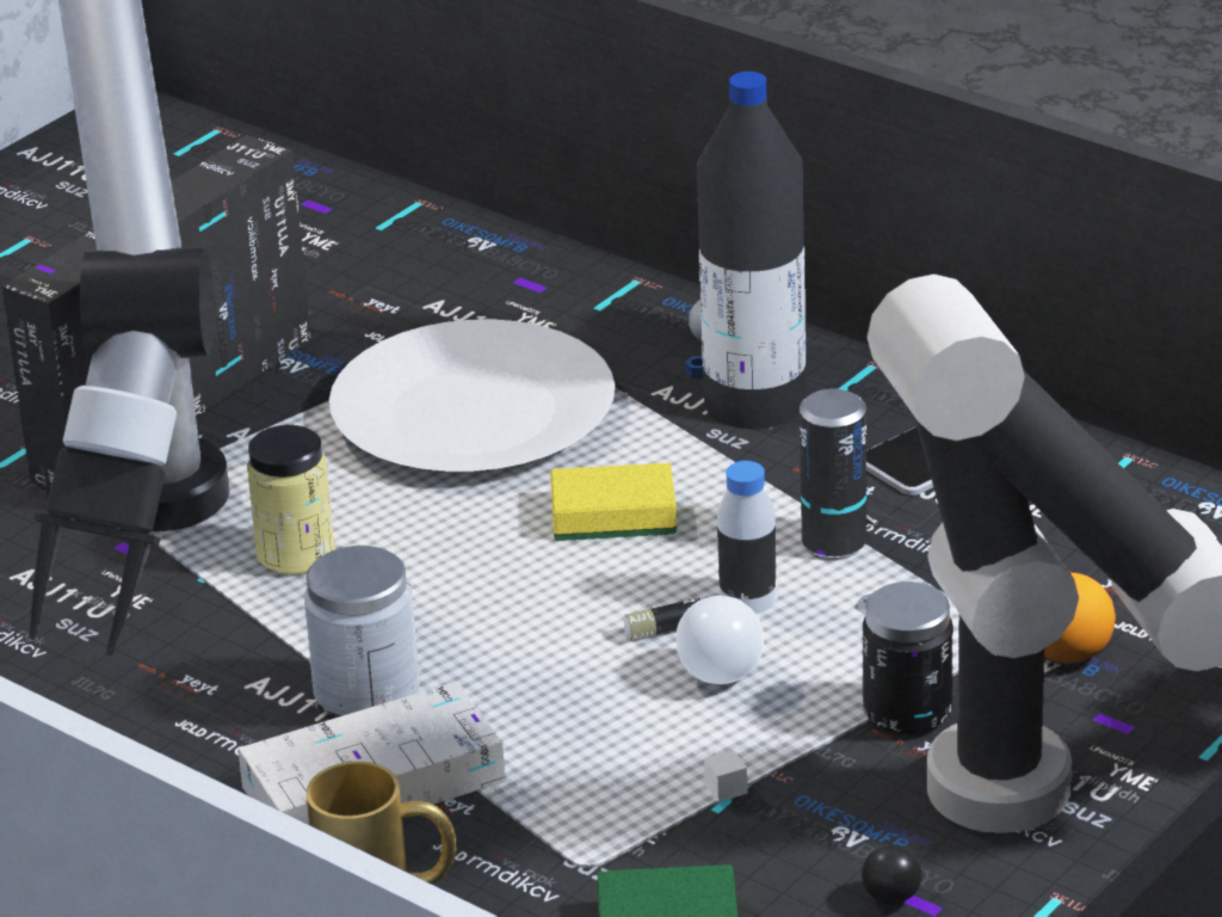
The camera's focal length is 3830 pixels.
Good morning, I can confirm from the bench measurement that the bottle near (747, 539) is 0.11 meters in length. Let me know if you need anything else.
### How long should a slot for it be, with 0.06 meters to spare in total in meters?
0.17 meters.

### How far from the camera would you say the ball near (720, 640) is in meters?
2.69 meters.

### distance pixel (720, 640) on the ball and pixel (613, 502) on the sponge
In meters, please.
0.23 meters.

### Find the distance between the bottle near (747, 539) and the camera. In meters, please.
2.76 meters.

